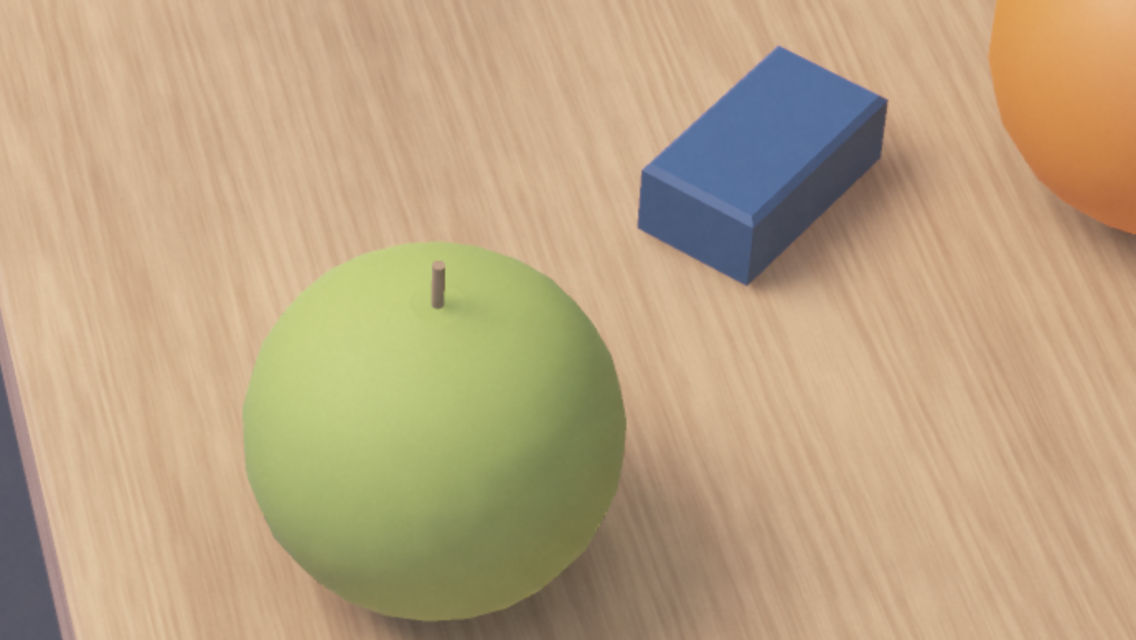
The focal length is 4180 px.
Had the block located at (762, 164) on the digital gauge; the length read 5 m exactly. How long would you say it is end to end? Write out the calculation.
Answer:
5 m can't be right, so I'll go by the picture.
Distance ≈ 88.7 cm
Edge pixels: (675, 246), (849, 80)
Size in pixels = sqrt((849 - 675)^2 + (246 - 80)^2) = 240 px
Real size = distance * size in pixels / focal length = 88.7 * 240 / 4180 = 5.1 cm
